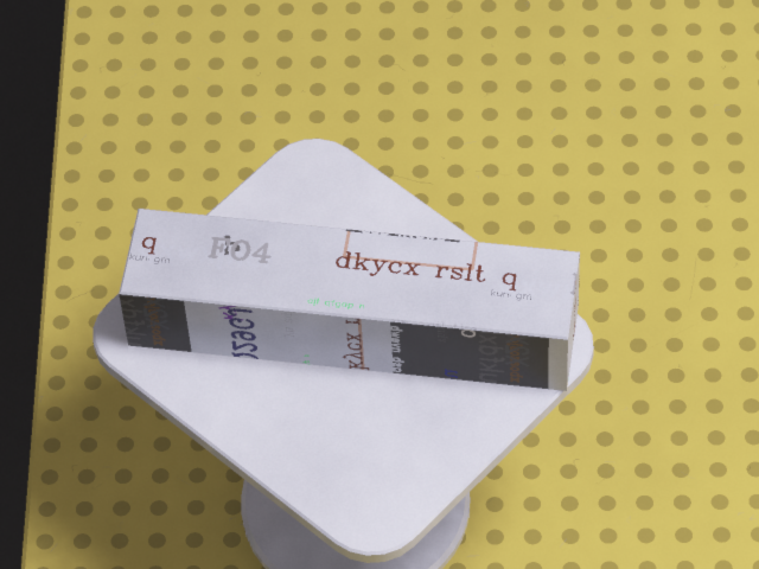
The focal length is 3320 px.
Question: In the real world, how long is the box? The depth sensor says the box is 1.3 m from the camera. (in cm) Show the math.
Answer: Distance from the camera ≈ 130.0 cm, as given
Endpoints: (124, 276), (575, 321)
Span in pixels = √((575 − 124)² + (321 − 276)²) = 453 px
Real span = distance from the camera × span in pixels ÷ focal length = 130.0 × 453 ÷ 3320 = 17.7 cm
